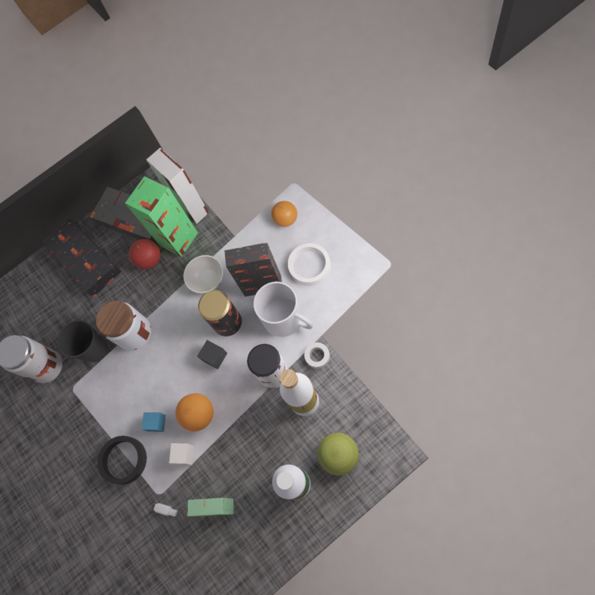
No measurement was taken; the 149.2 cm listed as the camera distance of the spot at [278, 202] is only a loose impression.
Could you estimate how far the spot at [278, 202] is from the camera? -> approximately 132.5 cm
